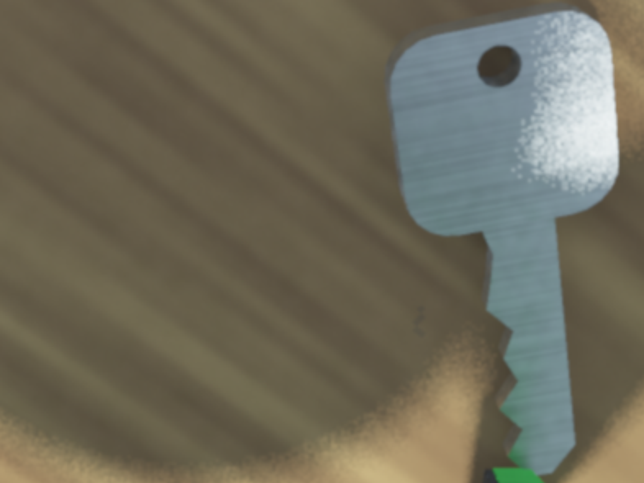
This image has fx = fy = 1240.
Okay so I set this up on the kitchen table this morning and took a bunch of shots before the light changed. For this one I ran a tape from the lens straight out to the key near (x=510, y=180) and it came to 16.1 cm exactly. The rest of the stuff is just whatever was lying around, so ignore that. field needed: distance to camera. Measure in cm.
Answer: 16.1
